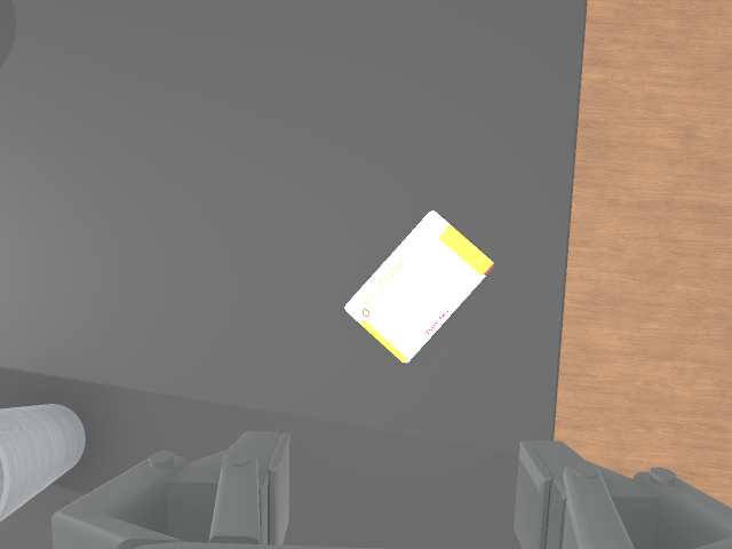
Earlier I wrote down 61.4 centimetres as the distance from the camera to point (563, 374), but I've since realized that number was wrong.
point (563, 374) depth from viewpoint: 107.9 centimetres.
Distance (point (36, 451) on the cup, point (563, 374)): 98.7 centimetres.
